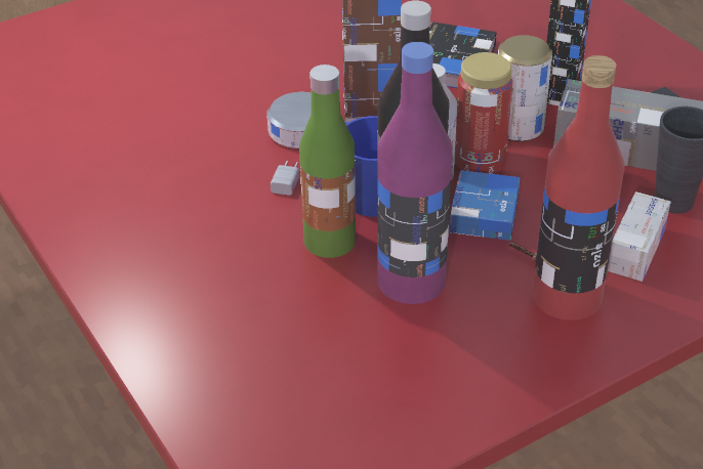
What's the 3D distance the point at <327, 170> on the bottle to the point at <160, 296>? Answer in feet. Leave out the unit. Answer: 0.8
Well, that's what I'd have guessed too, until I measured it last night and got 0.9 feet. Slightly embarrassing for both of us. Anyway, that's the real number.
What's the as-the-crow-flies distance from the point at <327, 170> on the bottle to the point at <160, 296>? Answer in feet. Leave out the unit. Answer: 0.9
